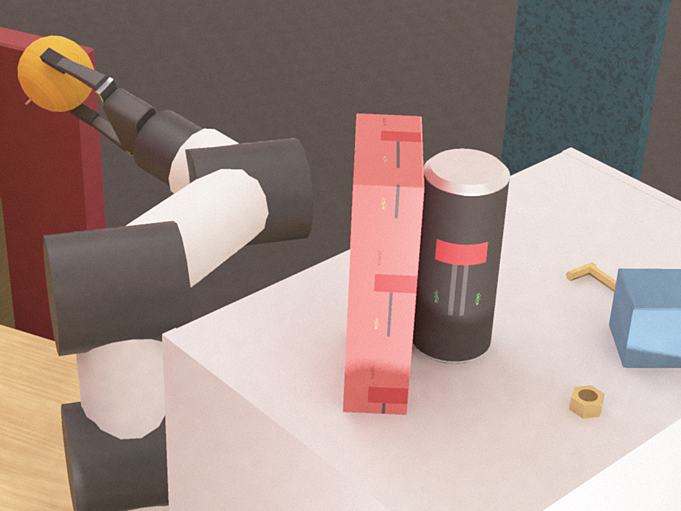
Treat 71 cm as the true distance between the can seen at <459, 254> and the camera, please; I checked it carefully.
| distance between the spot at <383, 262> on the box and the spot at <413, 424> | 9 cm. |
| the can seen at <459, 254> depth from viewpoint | 71 cm. |
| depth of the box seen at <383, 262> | 66 cm. |
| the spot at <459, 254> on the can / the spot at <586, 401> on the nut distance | 10 cm. |
